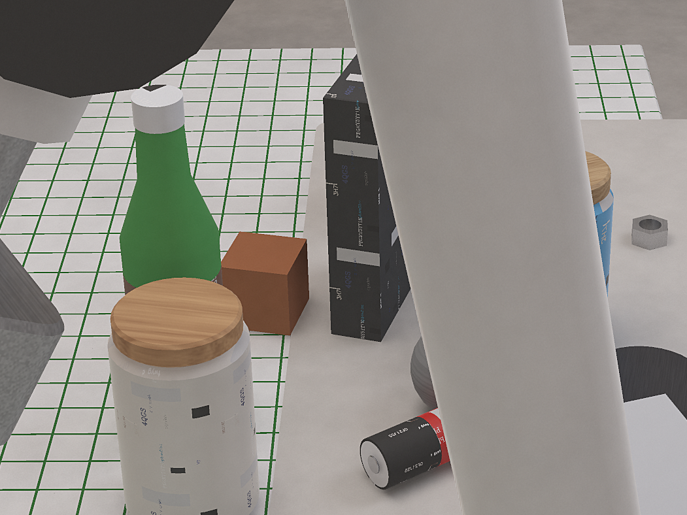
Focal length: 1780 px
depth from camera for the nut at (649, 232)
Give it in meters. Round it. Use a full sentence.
The camera is separated from the nut at (649, 232) by 1.31 metres.
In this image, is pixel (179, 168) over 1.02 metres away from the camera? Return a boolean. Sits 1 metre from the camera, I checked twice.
false
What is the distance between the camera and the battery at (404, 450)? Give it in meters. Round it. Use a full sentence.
The battery at (404, 450) sits 1.02 metres from the camera.
